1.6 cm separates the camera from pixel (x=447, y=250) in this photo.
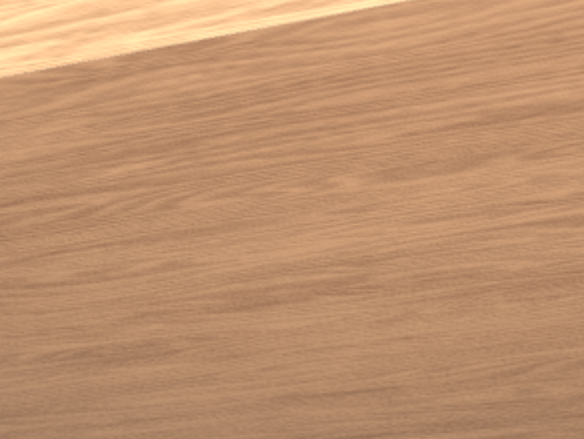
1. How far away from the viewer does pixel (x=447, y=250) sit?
About 1.65 metres, going by the photo. Is 1.6 cm a typo?
